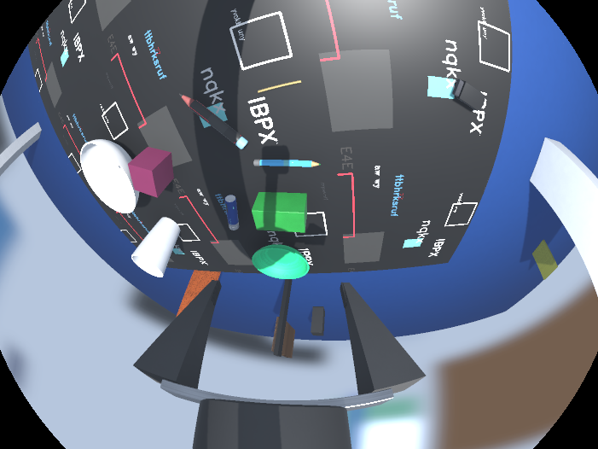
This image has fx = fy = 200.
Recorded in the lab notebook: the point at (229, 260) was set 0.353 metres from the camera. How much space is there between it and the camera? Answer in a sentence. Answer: No need to estimate: it's 0.353 metres.
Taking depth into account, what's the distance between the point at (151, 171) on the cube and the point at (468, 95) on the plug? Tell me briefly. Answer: 0.314 metres
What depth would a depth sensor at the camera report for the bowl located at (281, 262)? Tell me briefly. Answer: 0.328 metres from the camera.
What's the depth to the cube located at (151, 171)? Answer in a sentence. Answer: It's 0.168 metres away.
